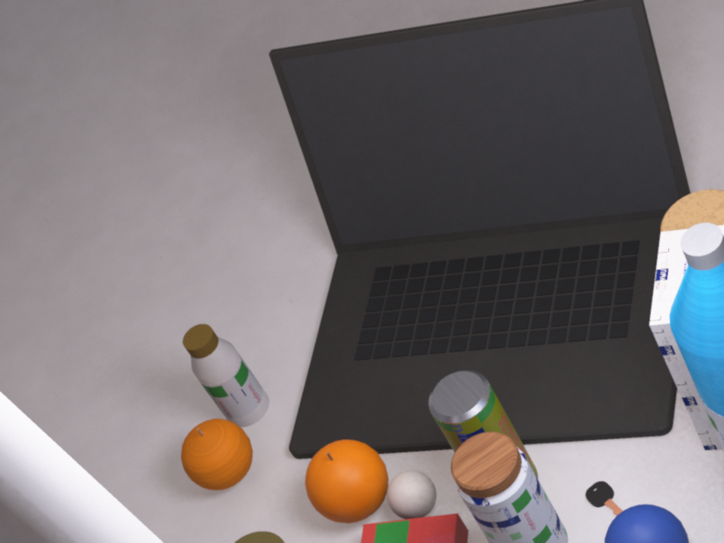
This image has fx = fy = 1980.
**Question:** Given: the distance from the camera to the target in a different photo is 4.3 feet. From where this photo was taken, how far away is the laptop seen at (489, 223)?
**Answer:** 6.2 feet.

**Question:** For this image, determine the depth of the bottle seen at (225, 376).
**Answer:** 5.9 feet.

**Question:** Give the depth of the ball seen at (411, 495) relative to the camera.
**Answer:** 5.5 feet.

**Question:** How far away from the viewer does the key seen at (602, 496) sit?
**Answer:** 5.4 feet.

